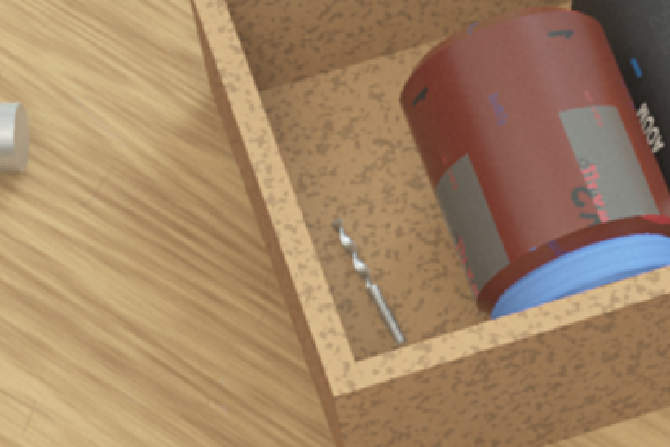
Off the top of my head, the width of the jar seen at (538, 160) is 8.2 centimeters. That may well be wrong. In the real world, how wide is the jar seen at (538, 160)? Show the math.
Depth ≈ 98.8 cm
Edges: (436, 196), (637, 119)
Size in the image = √((637 - 436)² + (196 - 119)²) = 215 px
Focal length ≈ 2790 px
Real size = depth · size in the image / focal length = 98.8 · 215 / 2790 = 7.6 cm
